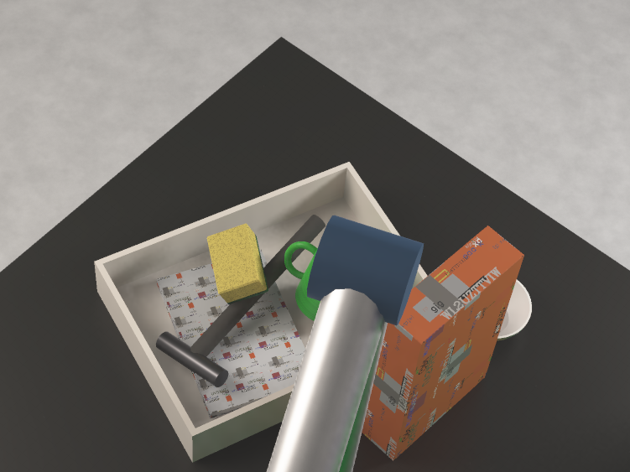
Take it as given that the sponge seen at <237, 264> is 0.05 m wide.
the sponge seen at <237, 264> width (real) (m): 0.05
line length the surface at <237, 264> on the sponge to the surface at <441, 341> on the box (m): 0.27
